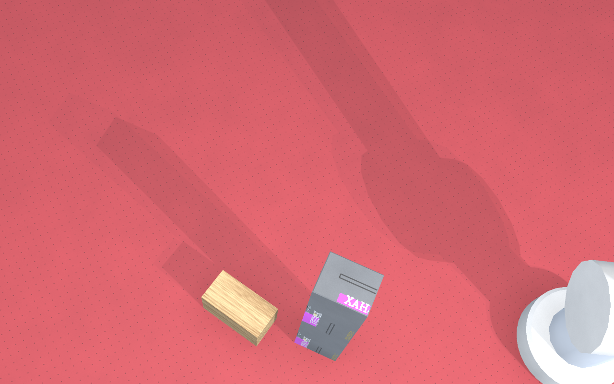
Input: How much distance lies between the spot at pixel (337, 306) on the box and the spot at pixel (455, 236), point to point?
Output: ~29.3 centimeters
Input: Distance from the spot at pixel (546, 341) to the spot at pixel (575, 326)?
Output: ~8.7 centimeters
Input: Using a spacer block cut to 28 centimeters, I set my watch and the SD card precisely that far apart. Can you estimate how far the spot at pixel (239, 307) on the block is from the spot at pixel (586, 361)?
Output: ~35.9 centimeters
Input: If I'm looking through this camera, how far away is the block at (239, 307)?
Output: ~66.3 centimeters
